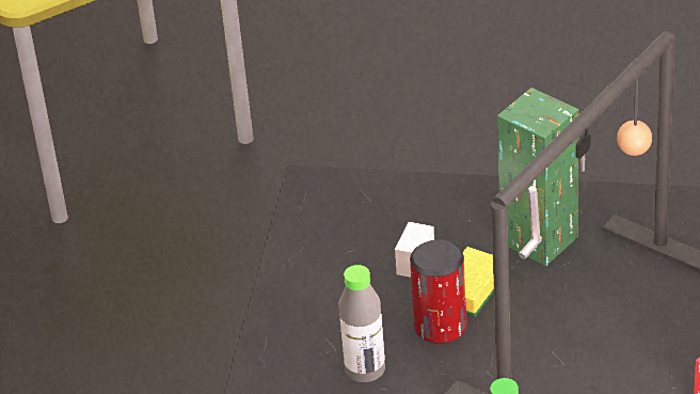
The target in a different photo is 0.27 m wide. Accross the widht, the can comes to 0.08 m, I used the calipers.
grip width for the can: 0.08 m.
